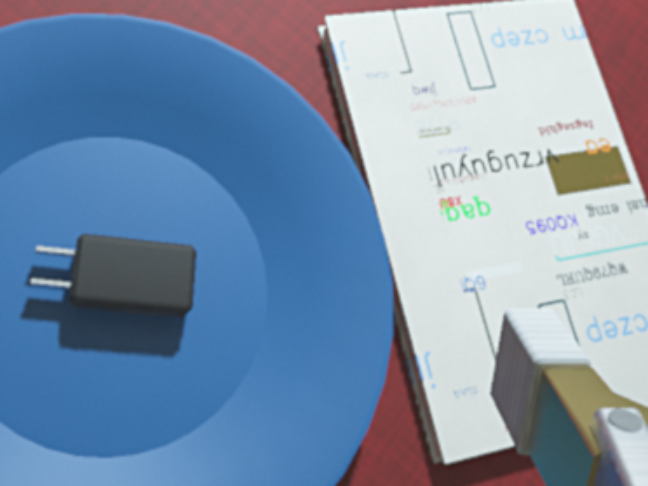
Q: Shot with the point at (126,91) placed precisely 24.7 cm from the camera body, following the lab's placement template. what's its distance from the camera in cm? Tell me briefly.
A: That's given as 24.7 cm.
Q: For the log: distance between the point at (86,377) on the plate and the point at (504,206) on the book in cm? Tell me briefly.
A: 15.1 cm
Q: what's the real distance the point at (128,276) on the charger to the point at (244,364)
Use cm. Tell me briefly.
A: It comes to 4.6 cm.
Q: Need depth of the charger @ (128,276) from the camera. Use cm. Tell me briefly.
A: That's 22.7 cm.
